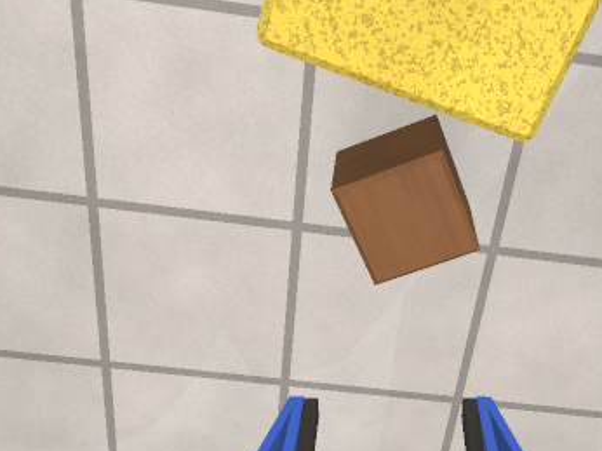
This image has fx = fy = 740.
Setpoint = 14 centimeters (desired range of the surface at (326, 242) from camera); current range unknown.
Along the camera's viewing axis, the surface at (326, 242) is 19.8 centimeters out.
